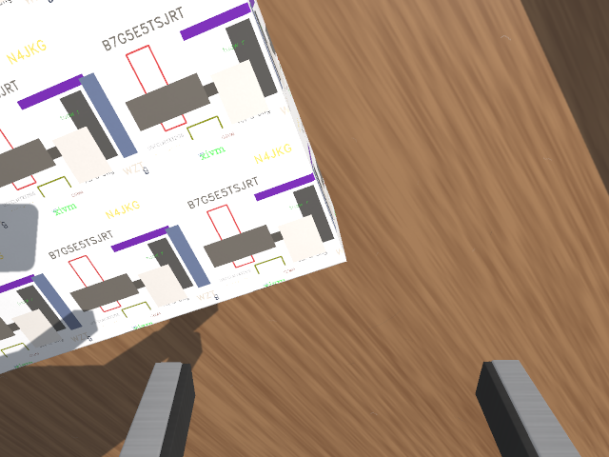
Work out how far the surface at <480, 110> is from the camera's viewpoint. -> 8.4 inches.
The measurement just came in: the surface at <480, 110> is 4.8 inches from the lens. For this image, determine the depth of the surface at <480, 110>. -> 4.8 inches.
